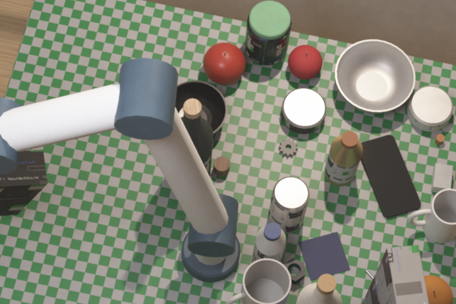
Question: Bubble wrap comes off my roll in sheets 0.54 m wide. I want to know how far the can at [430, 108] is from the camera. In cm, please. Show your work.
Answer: Physical size: about 8.4 cm
Edges: (410, 100), (450, 116)
Size in the image = sqrt((450 - 410)^2 + (116 - 100)^2) = 43 px
Focal length: about 1360 px
Distance = focal length * physical size / size in the image = 1360 * 8.4 / 43 = 265.7 cm
